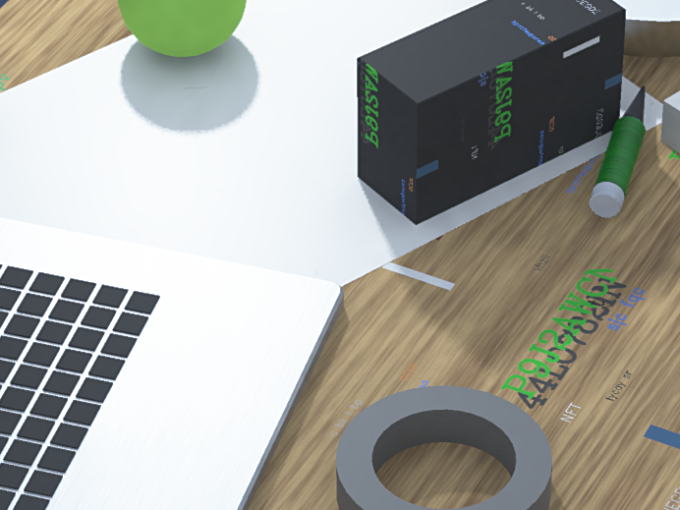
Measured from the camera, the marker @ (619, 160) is 1.87 metres away.
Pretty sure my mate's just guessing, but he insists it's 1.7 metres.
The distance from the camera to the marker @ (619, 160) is 1.87 metres.
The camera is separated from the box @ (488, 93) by 1.83 metres.
